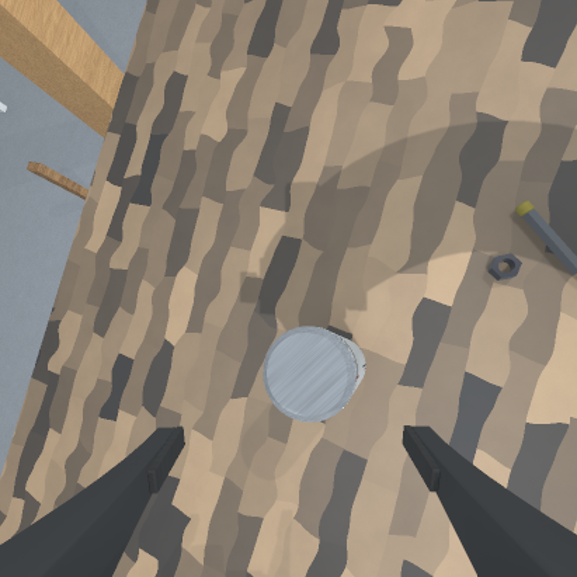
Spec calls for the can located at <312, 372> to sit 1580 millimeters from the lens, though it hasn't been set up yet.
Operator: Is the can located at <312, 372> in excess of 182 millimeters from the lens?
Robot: No
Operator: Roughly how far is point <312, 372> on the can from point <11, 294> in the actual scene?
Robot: 2011 millimeters
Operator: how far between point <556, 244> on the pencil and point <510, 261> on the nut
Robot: 33 millimeters
